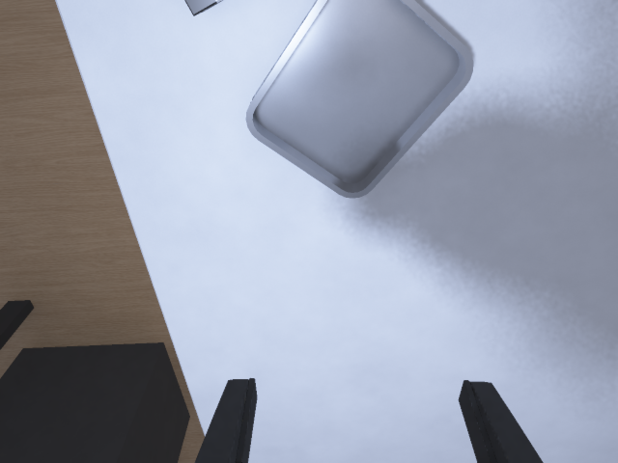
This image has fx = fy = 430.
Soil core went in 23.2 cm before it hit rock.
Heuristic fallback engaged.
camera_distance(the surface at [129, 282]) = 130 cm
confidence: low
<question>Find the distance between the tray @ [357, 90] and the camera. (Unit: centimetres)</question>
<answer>25.7</answer>
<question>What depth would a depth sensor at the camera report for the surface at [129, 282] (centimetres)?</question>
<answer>151.2</answer>
